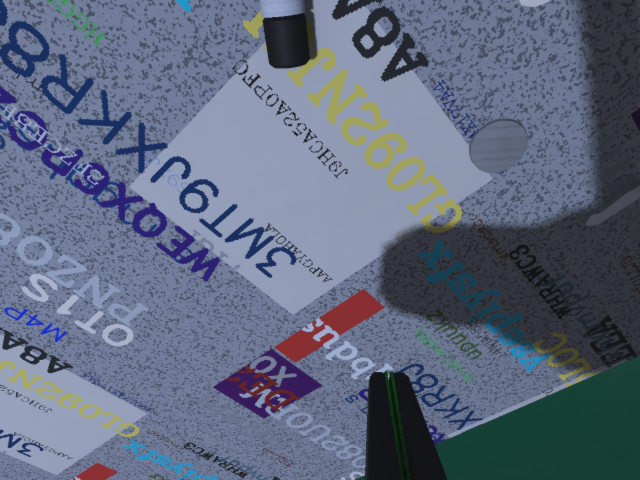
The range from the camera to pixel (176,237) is 16.4 cm.
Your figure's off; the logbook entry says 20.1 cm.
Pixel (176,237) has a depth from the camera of 20.1 cm.
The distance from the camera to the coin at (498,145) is 17.1 cm.
